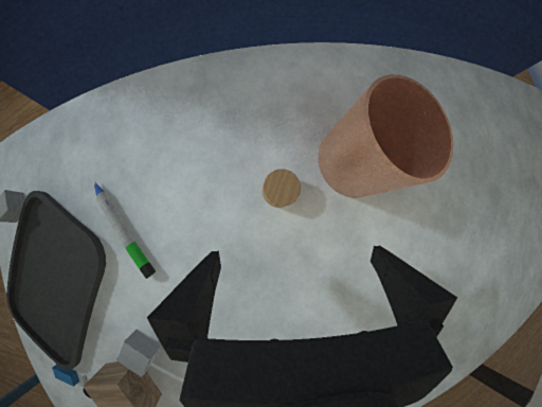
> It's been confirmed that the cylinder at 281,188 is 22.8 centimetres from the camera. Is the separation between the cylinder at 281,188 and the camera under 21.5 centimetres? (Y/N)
N
